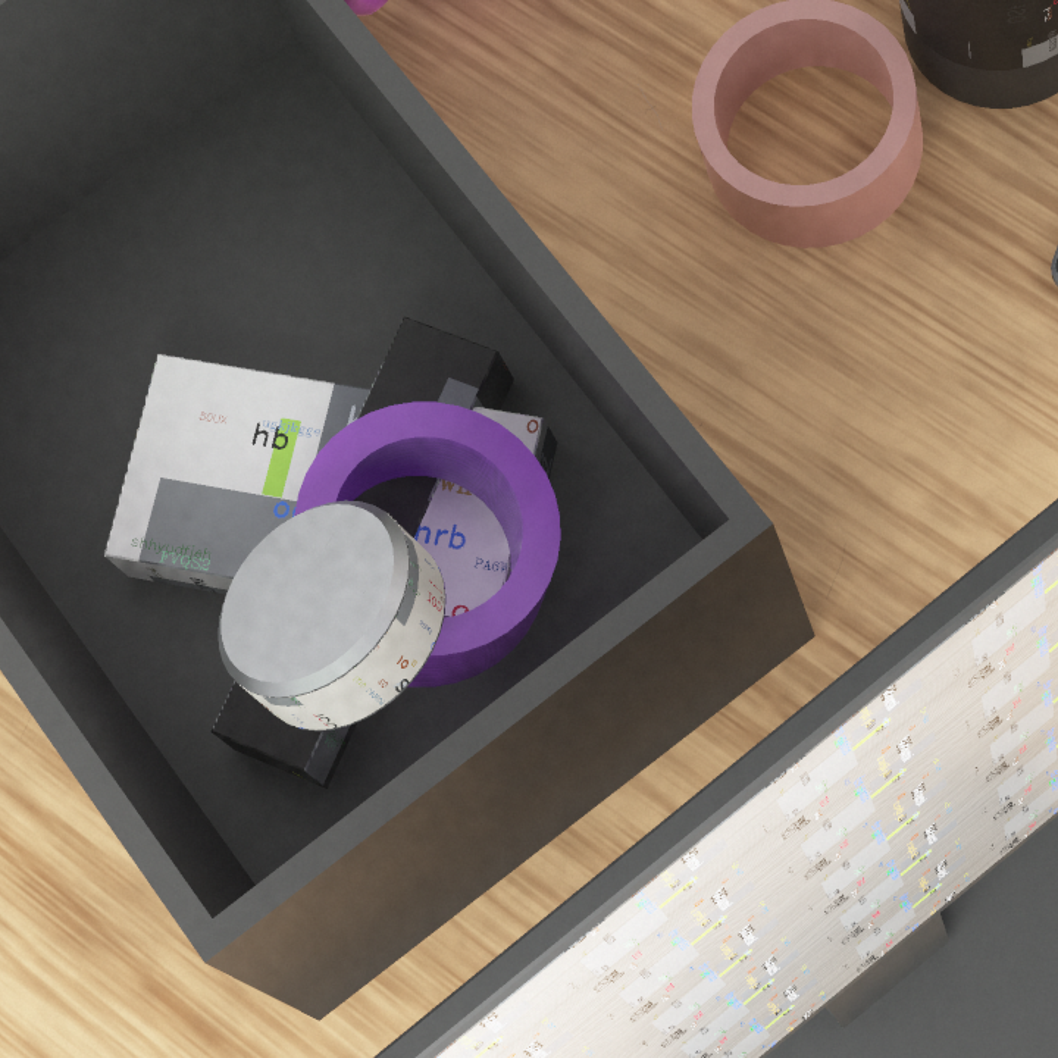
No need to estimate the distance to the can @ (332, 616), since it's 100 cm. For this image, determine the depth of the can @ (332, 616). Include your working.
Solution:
Distance ≈ 100.0 cm (from the question)
No estimate is needed, so the answer is 100.0 cm.
